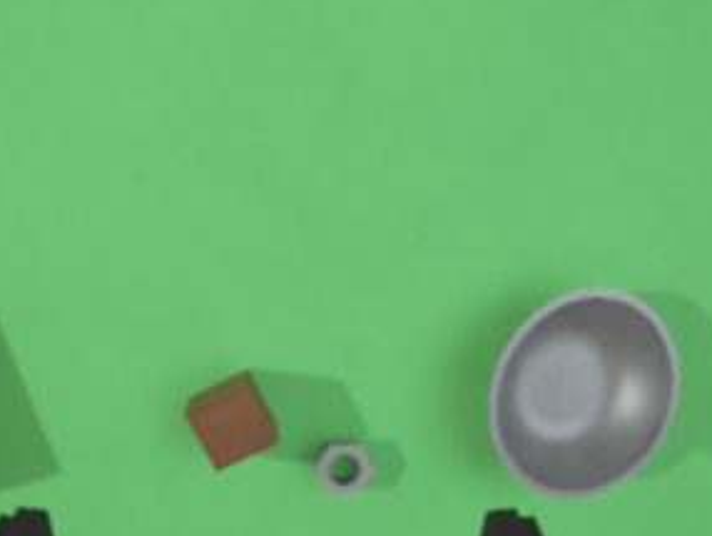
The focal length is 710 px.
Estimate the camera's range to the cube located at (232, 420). It's about 23.5 cm away.
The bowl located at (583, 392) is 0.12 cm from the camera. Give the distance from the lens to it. About 27.3 cm, going by the photo. Is 0.12 cm a typo?
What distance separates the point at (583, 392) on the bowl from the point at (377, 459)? approx 8.6 cm
